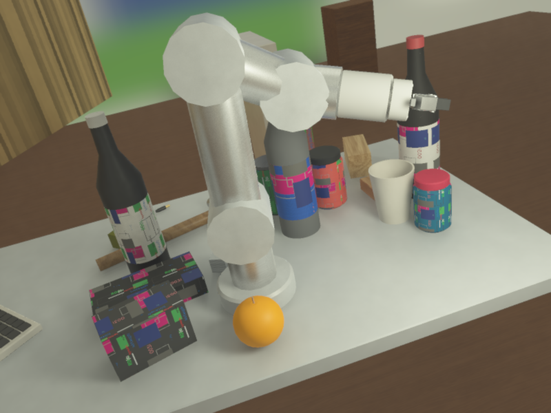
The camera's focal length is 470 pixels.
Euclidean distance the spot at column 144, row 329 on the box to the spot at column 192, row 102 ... 31 centimeters
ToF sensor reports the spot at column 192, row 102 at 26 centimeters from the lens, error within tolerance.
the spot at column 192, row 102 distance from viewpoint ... 26 centimeters
